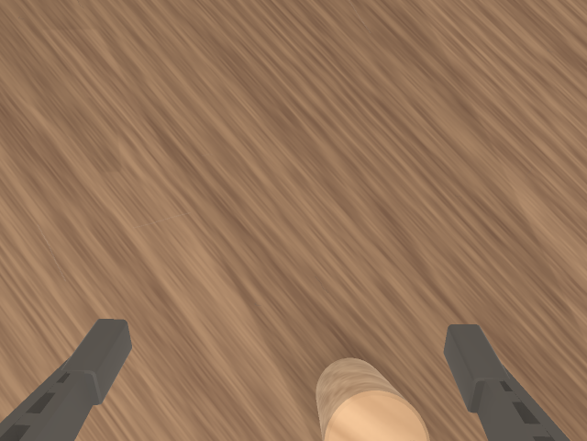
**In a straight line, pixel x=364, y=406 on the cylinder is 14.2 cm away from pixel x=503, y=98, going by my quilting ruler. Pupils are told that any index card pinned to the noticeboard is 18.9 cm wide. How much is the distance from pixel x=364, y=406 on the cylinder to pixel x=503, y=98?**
Straight line: 14.2 cm.

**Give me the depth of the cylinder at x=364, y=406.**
The camera is 10.9 cm from the cylinder at x=364, y=406.

